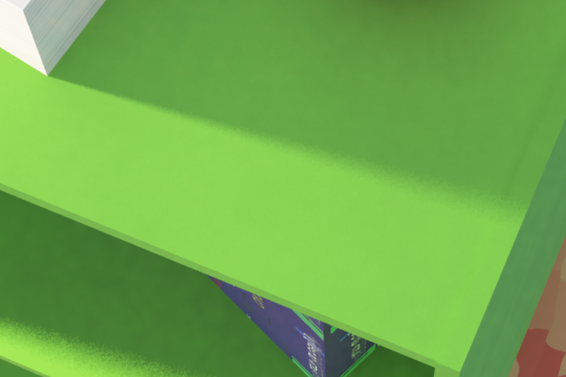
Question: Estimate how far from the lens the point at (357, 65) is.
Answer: 21.8 inches

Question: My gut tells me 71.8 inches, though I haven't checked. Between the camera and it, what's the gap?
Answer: 21.8 inches

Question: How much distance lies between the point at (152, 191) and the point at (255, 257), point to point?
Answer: 1.4 inches

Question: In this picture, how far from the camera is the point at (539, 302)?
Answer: 42.2 inches

